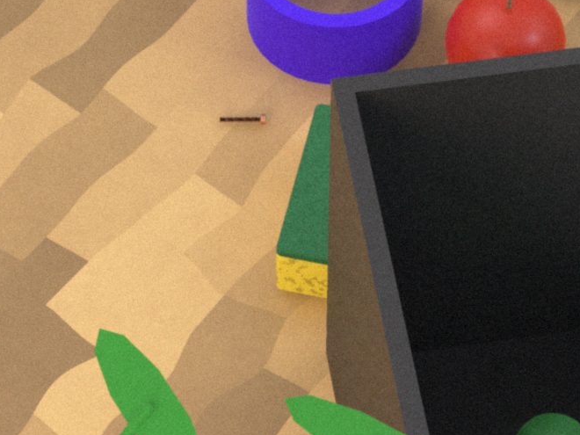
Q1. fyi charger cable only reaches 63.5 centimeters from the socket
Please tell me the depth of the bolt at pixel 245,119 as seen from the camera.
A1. 139.9 centimeters

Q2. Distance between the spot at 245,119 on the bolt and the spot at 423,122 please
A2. 24.9 centimeters

